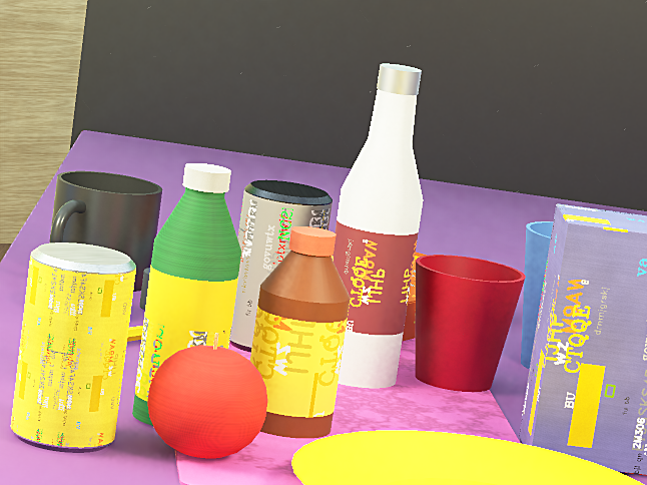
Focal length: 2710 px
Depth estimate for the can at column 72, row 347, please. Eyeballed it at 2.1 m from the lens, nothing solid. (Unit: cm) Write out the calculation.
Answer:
True span ≈ 6.5 cm
Opposite edges: (20, 341), (125, 354)
Apparent span = √((125 − 20)² + (354 − 341)²) = 106 px
Depth = focal length × true span / apparent span = 2710 × 6.5 / 106 = 166.2 cm
